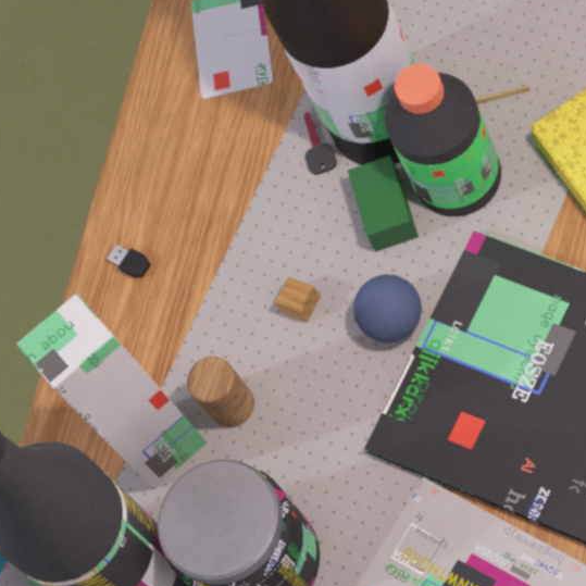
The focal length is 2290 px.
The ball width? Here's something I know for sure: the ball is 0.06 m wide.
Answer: It's 0.06 m.
